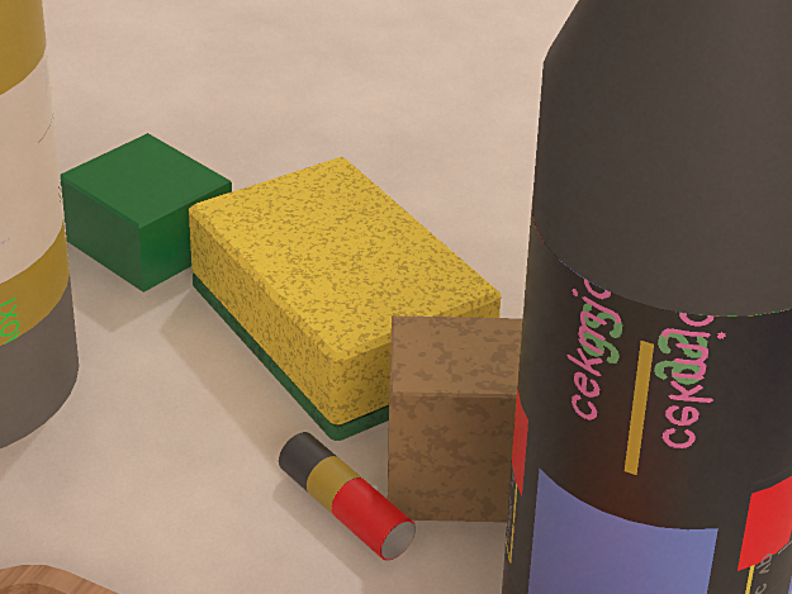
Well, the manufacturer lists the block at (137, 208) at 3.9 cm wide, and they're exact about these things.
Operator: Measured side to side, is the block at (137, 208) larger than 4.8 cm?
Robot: No.
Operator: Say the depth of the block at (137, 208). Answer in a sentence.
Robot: That's 43.7 cm.
